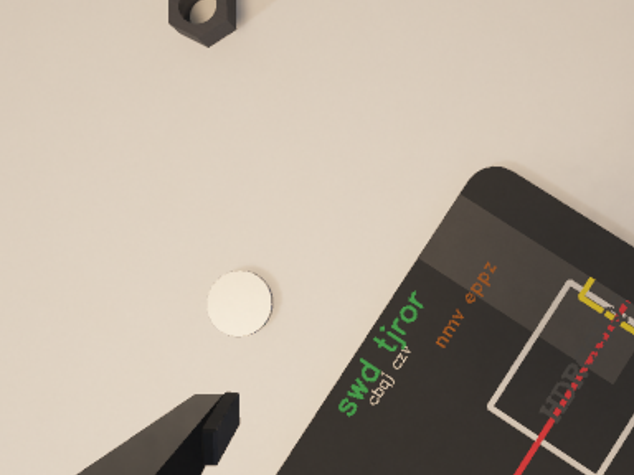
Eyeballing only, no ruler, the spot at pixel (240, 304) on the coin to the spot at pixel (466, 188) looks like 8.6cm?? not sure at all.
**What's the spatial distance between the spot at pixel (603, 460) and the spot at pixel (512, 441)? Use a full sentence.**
The distance from the spot at pixel (603, 460) to the spot at pixel (512, 441) is 2.8cm.

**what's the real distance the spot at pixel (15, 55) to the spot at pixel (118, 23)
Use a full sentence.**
Measured point to point, the spot at pixel (15, 55) and the spot at pixel (118, 23) are 3.7cm apart.

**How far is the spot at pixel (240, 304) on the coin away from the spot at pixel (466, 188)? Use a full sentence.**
Taking depth into account, the spot at pixel (240, 304) on the coin and the spot at pixel (466, 188) are 8.1cm apart.

